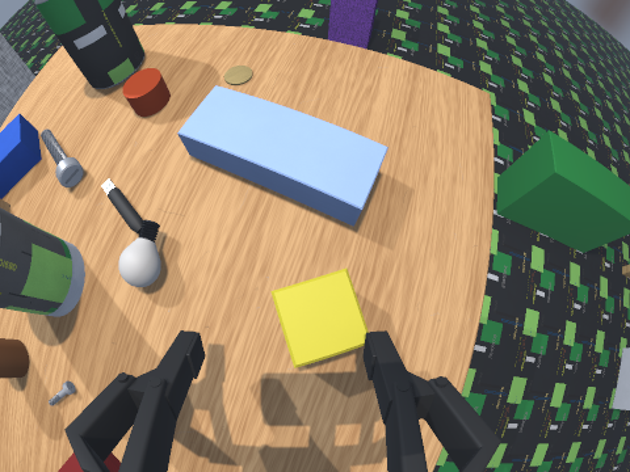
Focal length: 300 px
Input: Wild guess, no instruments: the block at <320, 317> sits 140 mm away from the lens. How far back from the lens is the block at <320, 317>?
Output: Roughly 135 mm.
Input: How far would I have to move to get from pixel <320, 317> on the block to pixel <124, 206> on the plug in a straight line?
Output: Roughly 148 mm.
